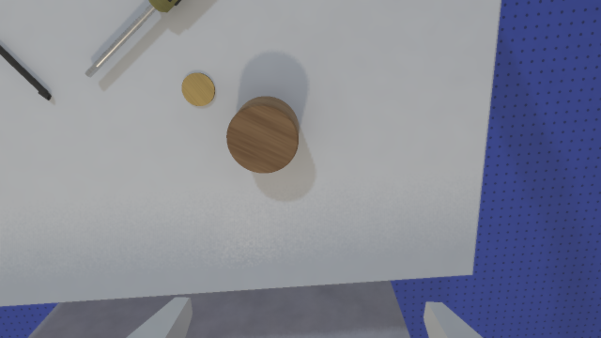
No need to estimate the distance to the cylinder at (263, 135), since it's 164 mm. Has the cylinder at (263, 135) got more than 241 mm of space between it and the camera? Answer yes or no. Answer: No.
